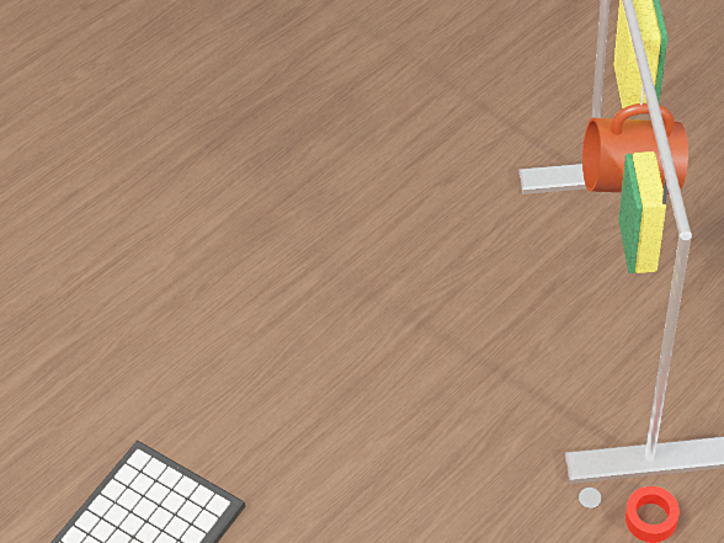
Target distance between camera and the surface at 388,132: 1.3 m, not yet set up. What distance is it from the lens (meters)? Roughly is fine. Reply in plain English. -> Relative to the camera, the surface at 388,132 sits at a depth of 1.7 m.
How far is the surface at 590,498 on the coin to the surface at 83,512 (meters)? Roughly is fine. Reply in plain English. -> The vector from the surface at 590,498 on the coin to the surface at 83,512 has a length of 0.5 m.
